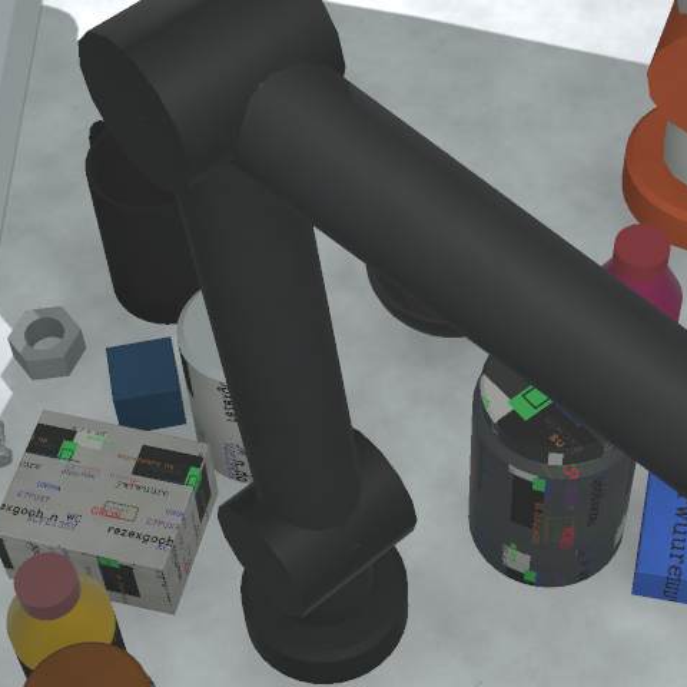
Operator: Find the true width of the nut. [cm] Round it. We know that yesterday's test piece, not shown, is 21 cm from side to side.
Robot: Edge to edge, the nut spans 4 cm.
